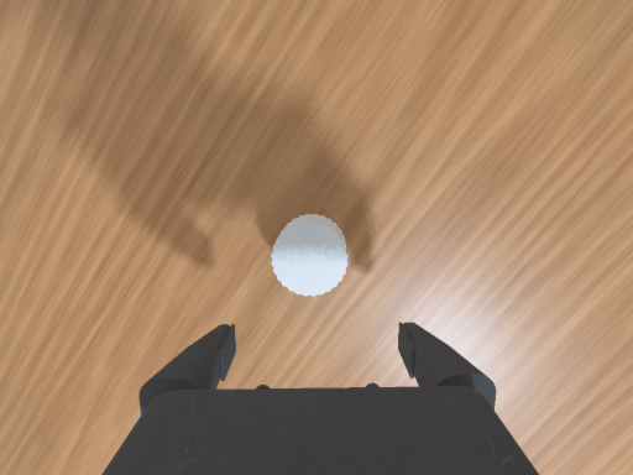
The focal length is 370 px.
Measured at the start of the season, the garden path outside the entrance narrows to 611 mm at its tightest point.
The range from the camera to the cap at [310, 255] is 177 mm.
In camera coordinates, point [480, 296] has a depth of 205 mm.
